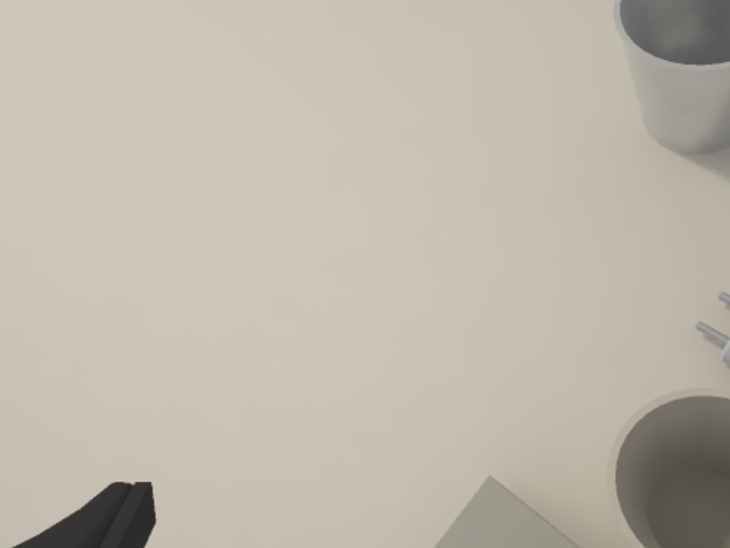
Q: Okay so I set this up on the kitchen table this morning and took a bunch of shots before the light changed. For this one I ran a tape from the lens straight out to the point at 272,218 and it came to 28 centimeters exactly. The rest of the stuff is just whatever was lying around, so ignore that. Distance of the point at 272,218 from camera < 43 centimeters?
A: yep
